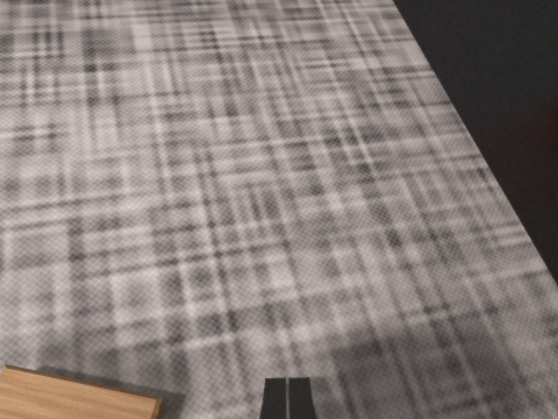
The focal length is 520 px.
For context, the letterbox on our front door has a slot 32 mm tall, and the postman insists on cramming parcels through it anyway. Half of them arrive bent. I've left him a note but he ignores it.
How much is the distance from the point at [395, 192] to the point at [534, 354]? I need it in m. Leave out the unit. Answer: 0.085
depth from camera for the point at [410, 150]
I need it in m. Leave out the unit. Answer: 0.249
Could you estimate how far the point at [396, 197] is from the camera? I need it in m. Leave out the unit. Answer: 0.232
